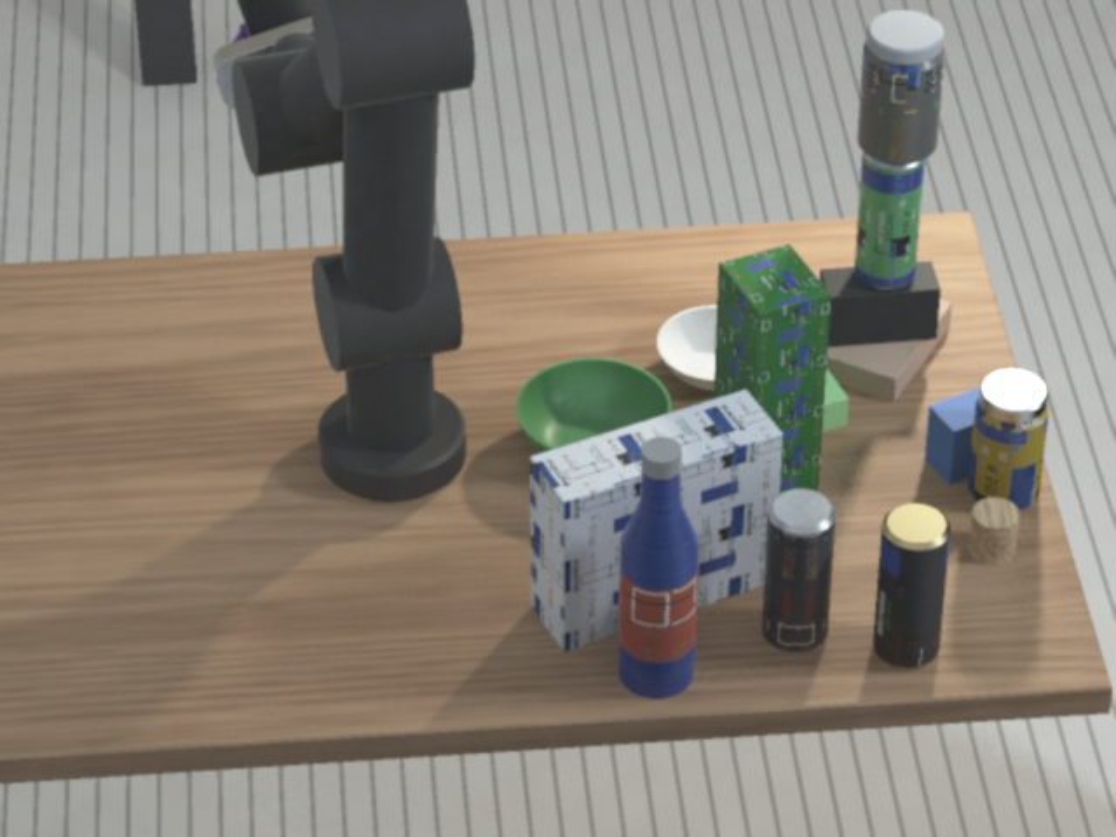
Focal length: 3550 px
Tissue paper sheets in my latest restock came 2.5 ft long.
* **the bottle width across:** 0.2 ft
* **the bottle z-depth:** 8.9 ft
